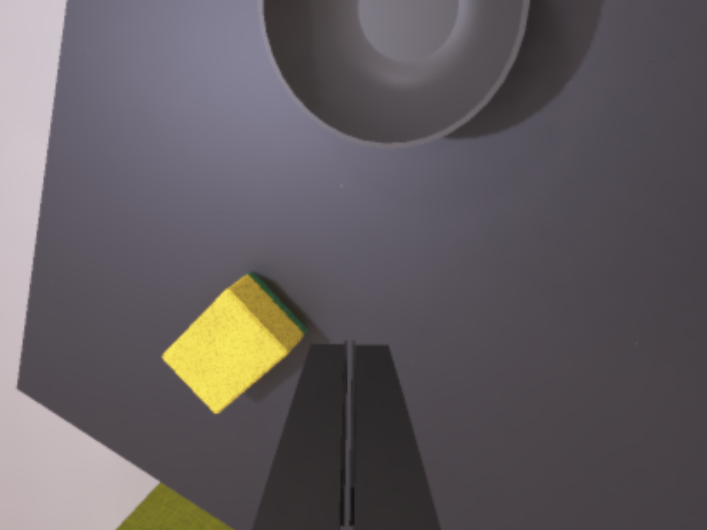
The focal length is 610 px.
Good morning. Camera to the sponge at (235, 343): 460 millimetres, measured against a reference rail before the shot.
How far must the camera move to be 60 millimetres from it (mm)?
400 millimetres
